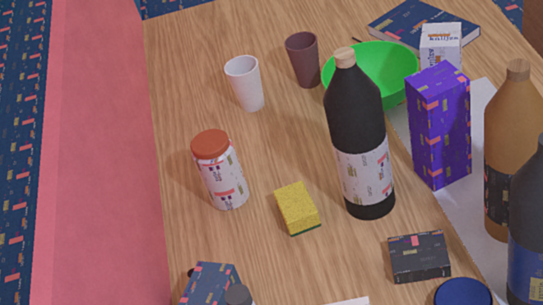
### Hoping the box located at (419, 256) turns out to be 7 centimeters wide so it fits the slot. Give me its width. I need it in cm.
9 centimeters

